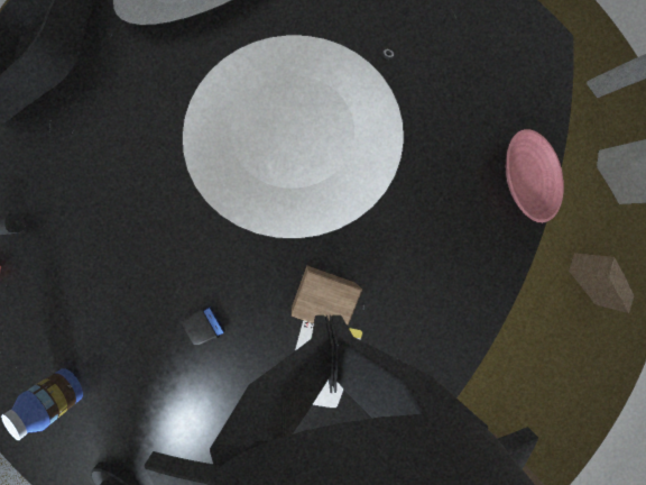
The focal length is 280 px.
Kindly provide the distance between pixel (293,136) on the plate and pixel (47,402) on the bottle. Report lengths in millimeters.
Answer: about 377 mm
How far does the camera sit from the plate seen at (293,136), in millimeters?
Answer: about 222 mm
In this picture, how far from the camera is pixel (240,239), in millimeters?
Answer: about 226 mm
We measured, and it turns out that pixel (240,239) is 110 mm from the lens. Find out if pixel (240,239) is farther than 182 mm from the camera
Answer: no
